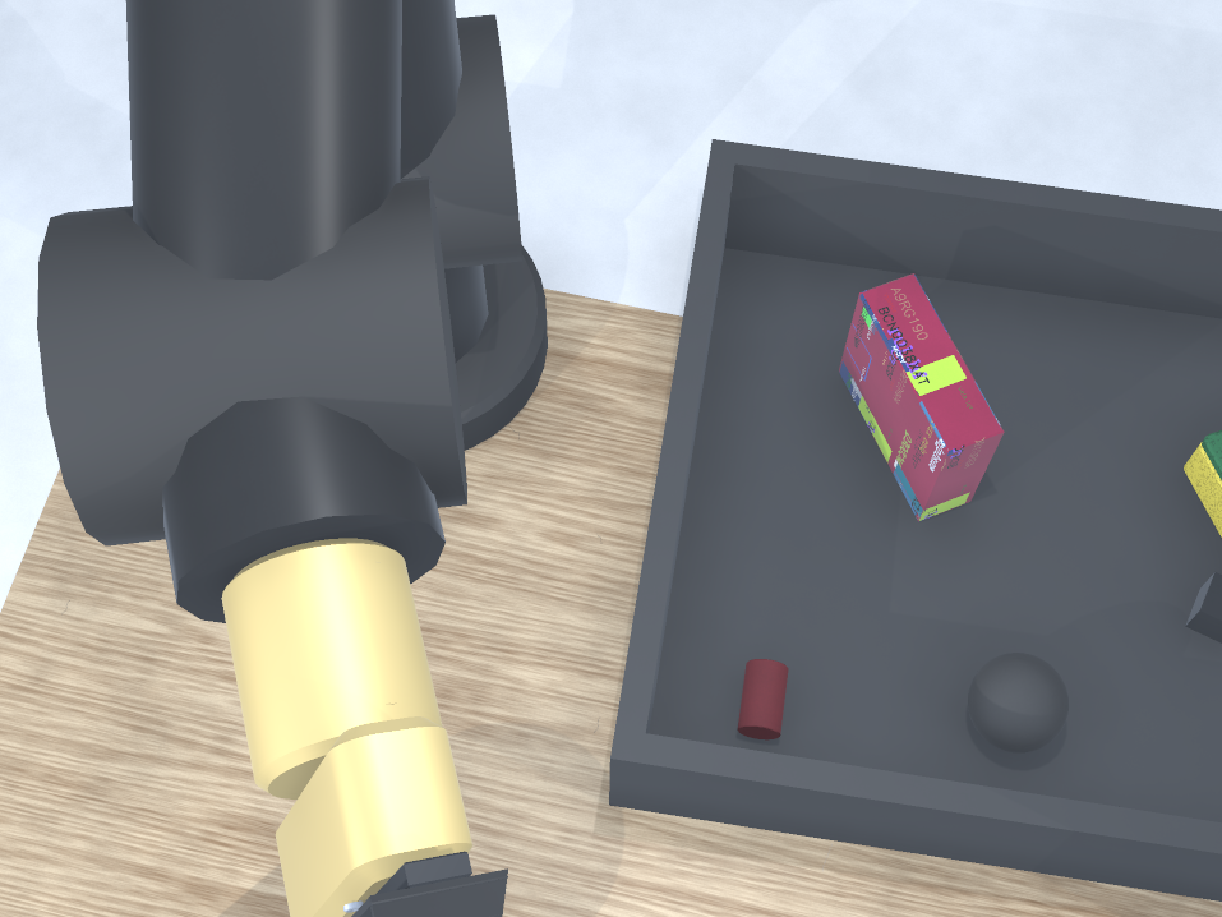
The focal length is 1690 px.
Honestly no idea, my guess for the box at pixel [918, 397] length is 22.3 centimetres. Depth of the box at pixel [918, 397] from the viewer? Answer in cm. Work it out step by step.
True size ≈ 10.9 cm
Endpoints: (862, 291), (972, 497)
Size in the image = √((972 − 862)² + (497 − 291)²) = 234 px
Distance from the camera = focal length × true size ÷ size in the image = 1690 × 10.9 ÷ 234 = 78.7 cm
